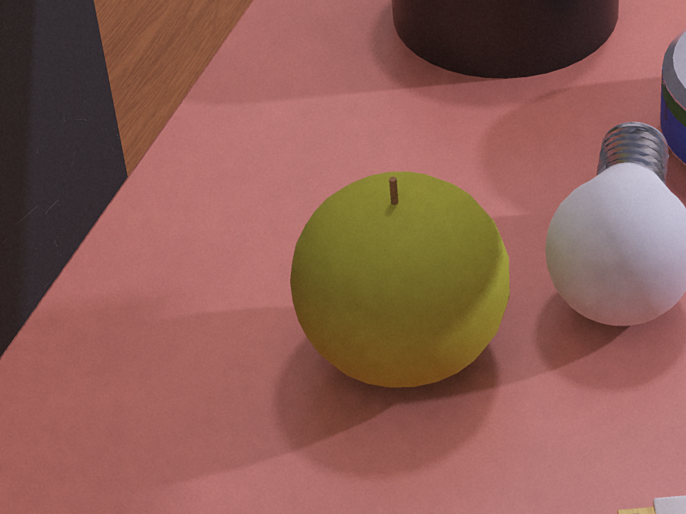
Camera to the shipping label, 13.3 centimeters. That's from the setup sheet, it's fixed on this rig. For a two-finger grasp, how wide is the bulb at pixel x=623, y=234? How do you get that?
Depth ≈ 69.1 cm
Endpoints: (545, 251), (684, 206)
Size in the image = √((684 − 545)² + (251 − 206)²) = 146 px
Focal length ≈ 1990 px
Real size = depth × size in the image / focal length = 69.1 × 146 / 1990 = 5.1 cm
